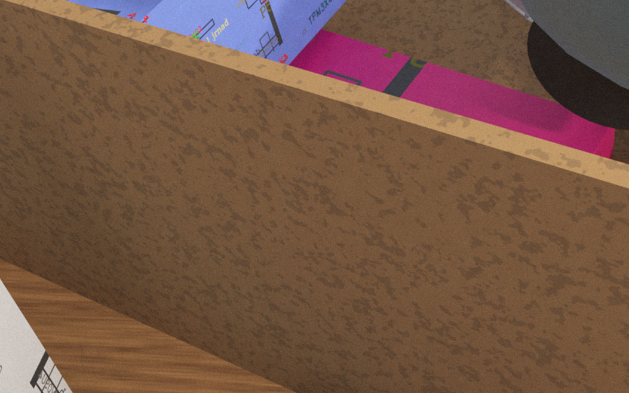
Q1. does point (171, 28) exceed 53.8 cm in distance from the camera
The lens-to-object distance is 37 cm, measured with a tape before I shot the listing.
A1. No

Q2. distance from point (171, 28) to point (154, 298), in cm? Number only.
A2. 10.3

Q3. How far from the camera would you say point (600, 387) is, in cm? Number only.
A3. 27.6

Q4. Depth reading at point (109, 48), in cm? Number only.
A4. 28

